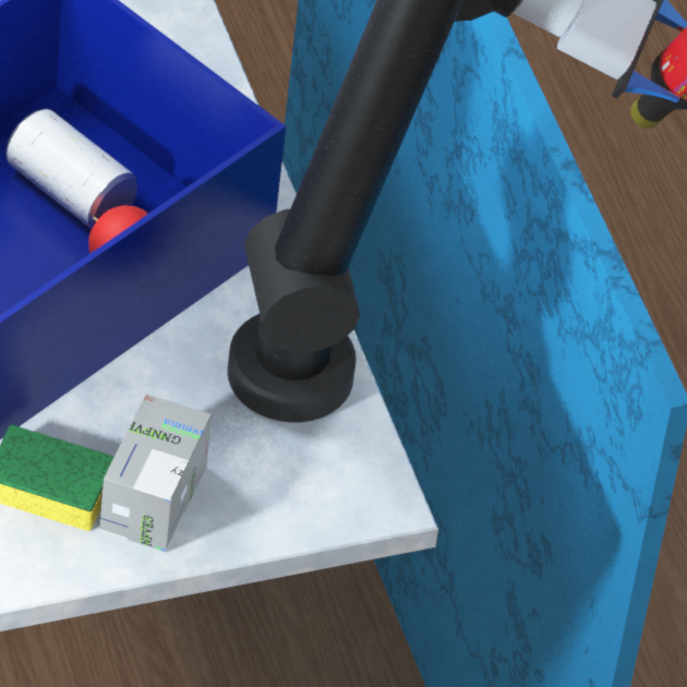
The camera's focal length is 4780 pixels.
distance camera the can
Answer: 4.58m
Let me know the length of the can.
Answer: 0.13m
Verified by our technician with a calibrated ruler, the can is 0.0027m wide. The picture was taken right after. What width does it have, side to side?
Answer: That 0.0027m doesn't fit this picture. I'd estimate 0.06m.
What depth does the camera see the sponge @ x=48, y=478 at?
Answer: 4.35m
